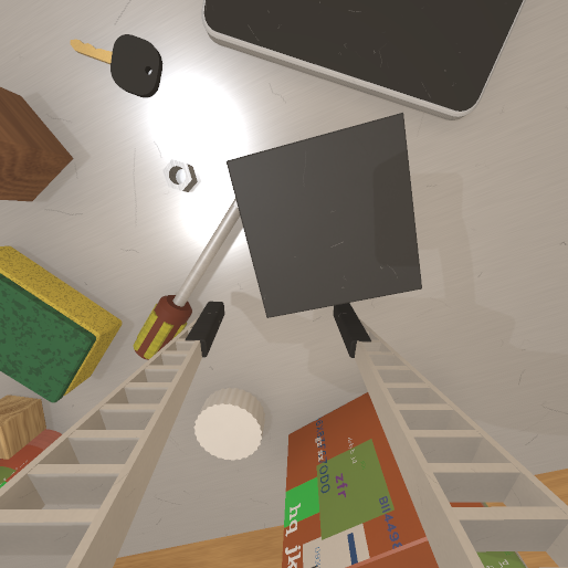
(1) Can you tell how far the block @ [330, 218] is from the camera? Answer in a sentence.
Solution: The range from the camera to the block @ [330, 218] is 9 cm.
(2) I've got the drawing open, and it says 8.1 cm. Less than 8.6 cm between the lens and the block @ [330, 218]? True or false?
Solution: true
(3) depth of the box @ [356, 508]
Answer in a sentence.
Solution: The camera is separated from the box @ [356, 508] by 11.2 cm.
